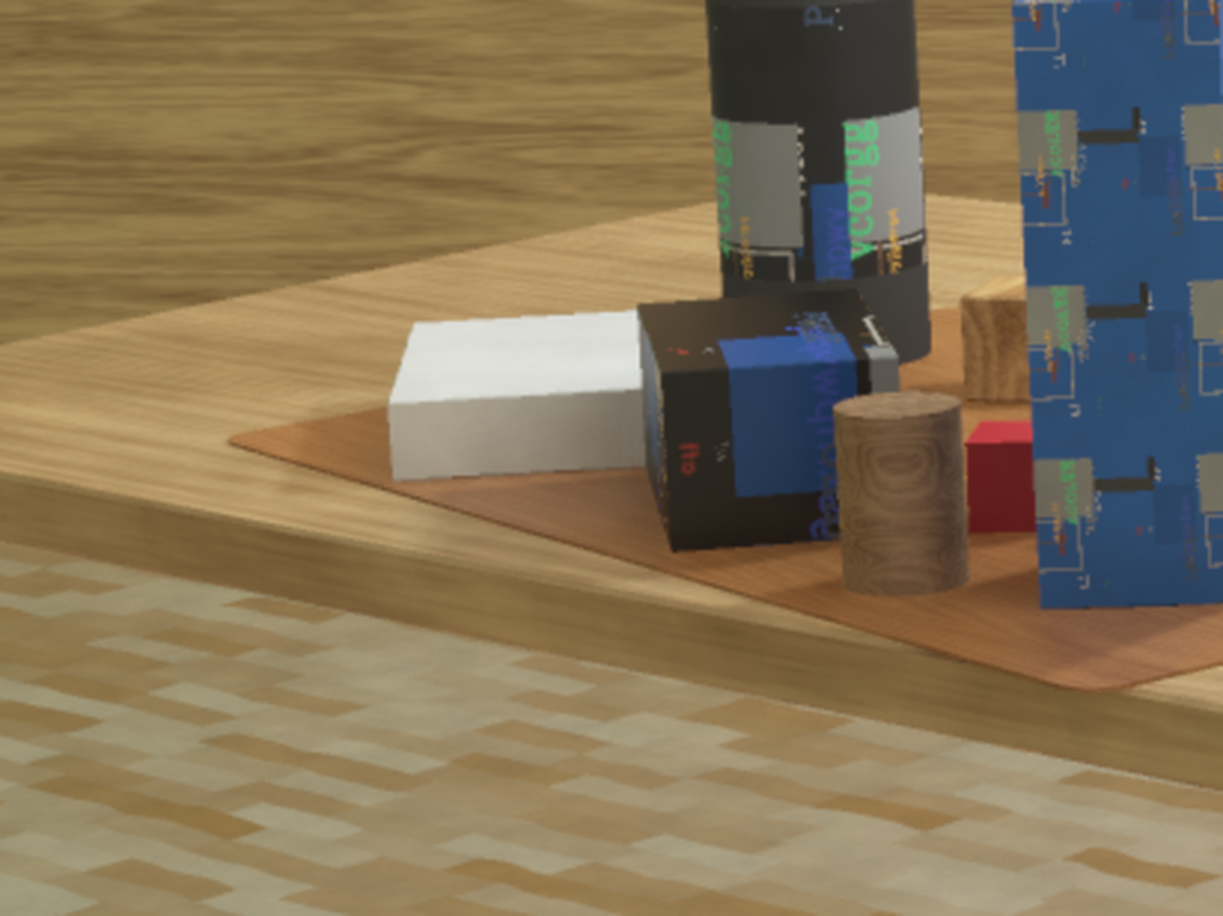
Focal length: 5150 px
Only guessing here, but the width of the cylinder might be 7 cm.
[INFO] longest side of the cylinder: 7 cm.
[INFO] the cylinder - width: 4 cm.
